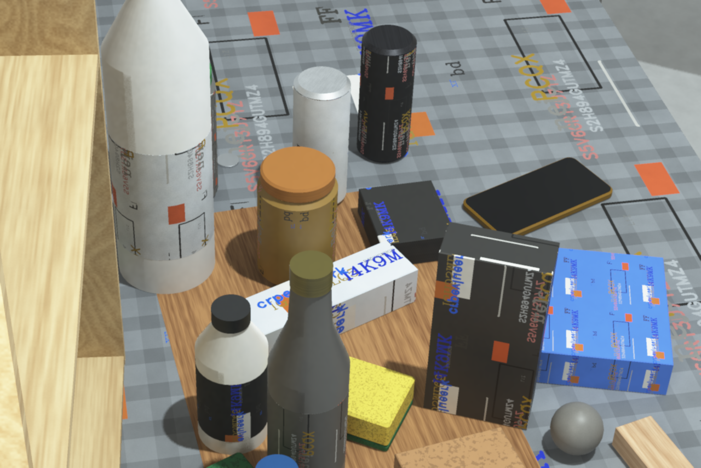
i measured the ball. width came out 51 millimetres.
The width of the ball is 51 millimetres.
